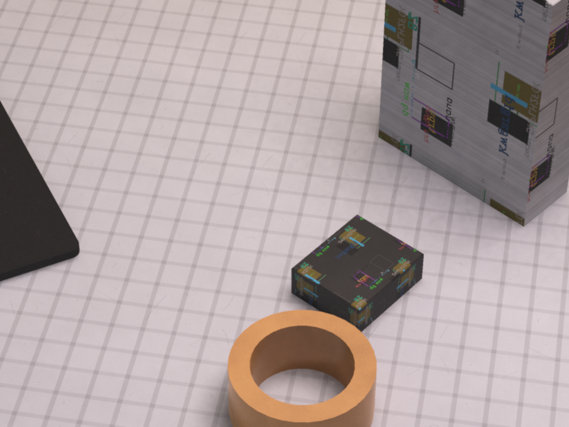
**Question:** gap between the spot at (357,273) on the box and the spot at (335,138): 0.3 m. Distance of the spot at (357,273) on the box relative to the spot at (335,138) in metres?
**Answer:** 0.3 m.

